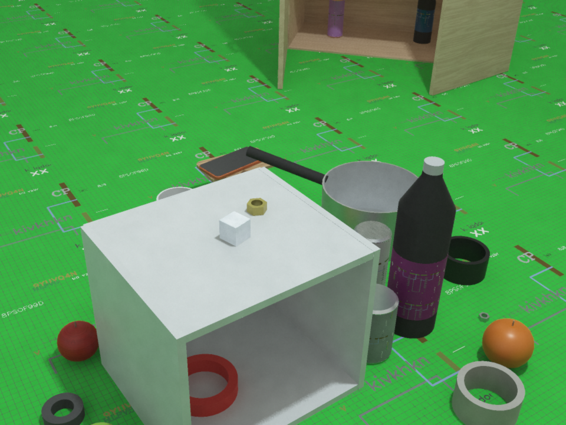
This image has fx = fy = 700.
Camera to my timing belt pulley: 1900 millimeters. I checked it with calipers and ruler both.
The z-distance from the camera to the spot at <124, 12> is 2635 millimeters.
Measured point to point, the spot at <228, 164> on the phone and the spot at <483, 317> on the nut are 608 millimeters apart.
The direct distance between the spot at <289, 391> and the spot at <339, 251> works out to 255 millimeters.
